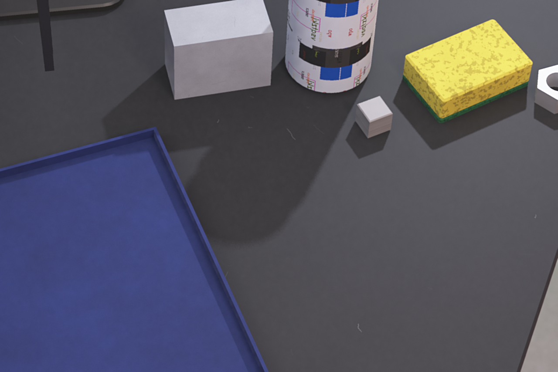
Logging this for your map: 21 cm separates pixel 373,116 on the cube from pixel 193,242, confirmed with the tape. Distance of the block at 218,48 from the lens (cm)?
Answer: 165
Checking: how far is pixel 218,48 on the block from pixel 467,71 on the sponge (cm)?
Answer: 23
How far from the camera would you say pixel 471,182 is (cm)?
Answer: 164
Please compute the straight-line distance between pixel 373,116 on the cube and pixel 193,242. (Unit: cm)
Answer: 21
